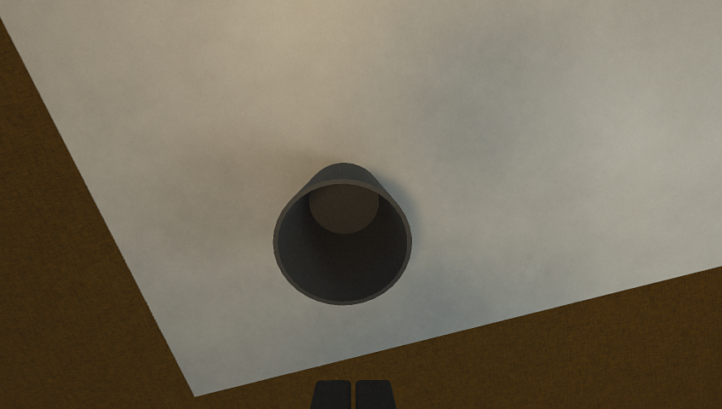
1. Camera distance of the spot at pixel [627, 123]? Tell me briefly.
36.3 cm, roughly.
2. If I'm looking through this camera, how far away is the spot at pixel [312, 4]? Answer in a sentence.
It's 32.9 cm away.
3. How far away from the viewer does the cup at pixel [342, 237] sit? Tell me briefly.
Depth: 38.1 cm.
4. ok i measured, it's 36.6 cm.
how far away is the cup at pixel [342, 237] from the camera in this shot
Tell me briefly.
36.6 cm, going by the figure you gave.
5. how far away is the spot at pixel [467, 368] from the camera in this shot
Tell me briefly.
117.2 cm.
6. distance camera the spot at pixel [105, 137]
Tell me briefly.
34.4 cm from the camera.
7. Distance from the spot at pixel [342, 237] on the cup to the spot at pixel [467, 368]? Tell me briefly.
93.3 cm
